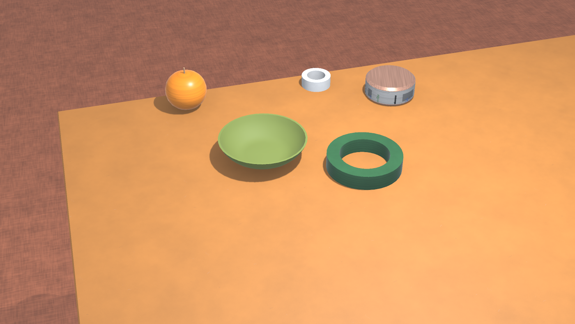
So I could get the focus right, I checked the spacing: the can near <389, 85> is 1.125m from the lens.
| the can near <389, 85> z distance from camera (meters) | 1.125 |
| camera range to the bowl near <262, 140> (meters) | 1.059 |
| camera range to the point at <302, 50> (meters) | 2.739 |
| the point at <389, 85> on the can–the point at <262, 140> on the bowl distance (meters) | 0.21 |
